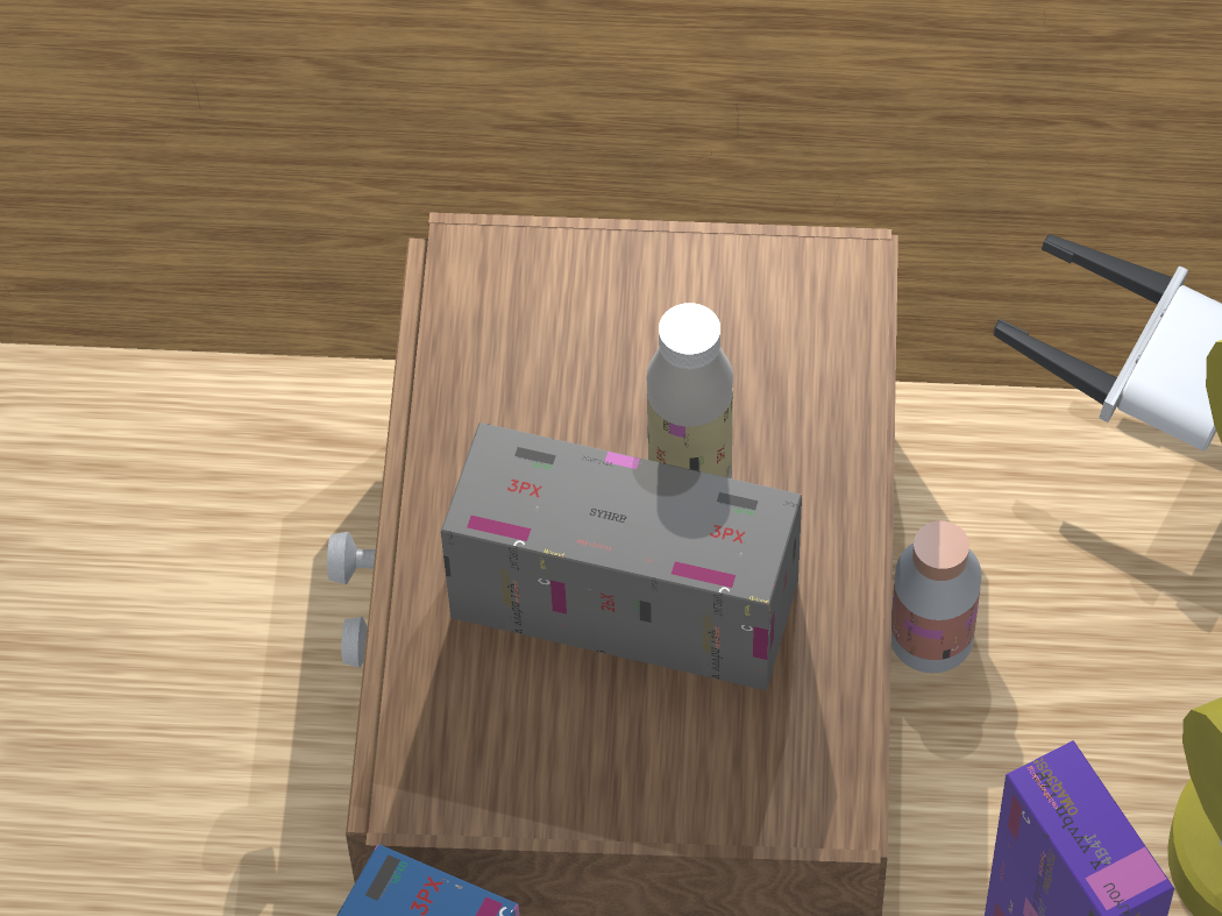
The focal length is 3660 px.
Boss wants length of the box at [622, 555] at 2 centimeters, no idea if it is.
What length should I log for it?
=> 17 centimeters.
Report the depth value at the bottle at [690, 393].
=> 178 centimeters.
